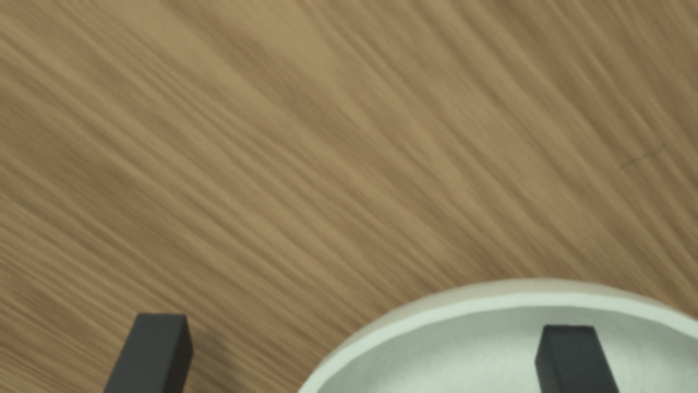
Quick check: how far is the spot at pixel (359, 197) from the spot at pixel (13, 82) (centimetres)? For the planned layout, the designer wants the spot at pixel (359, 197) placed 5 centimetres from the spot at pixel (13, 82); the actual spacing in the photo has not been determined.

about 6 centimetres

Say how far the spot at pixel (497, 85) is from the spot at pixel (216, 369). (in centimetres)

about 9 centimetres

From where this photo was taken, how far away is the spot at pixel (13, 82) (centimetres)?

about 11 centimetres

